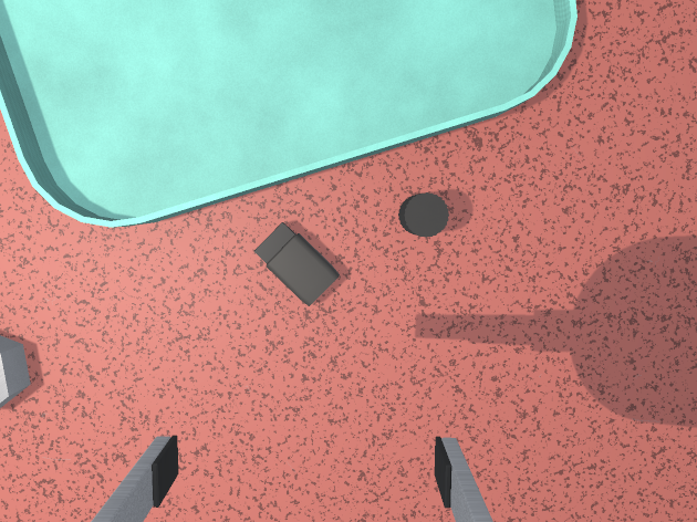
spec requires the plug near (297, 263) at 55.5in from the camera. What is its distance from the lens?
Approx. 11.4in
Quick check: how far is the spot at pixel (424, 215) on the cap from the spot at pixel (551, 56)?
Approx. 4.3in
